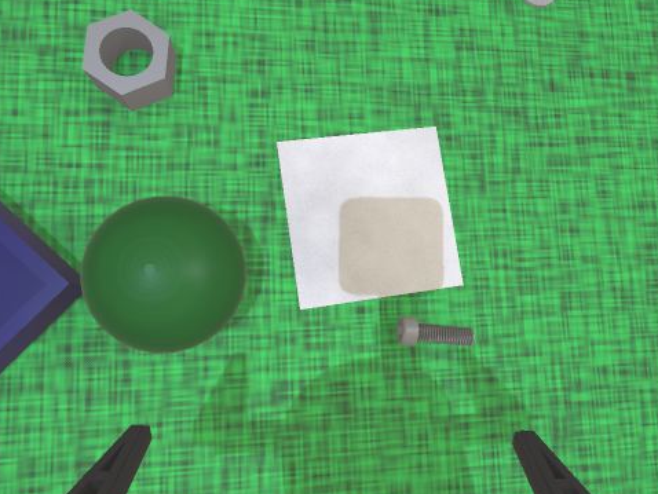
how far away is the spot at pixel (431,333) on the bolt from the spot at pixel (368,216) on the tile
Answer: Estimated: 5.8 cm.
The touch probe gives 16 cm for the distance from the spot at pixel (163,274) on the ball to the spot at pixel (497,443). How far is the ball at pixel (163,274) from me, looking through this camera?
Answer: 14.2 cm.
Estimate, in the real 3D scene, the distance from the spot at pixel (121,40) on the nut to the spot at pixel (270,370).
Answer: Straight line: 15.1 cm.
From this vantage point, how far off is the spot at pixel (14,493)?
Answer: It's 17.9 cm away.
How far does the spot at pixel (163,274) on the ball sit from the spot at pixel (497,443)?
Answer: I get 16 cm.
